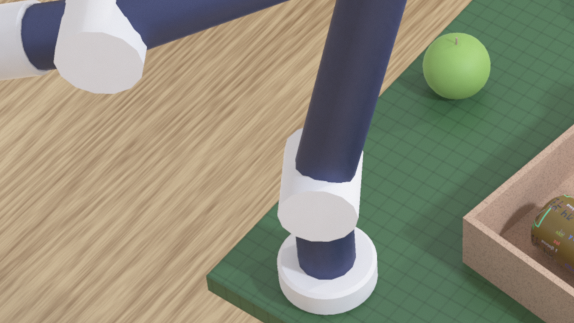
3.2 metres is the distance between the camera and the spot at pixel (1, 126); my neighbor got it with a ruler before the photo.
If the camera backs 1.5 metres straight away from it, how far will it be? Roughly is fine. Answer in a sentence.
That would be 4.7 metres.
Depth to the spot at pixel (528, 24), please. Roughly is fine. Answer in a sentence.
It's 2.3 metres away.
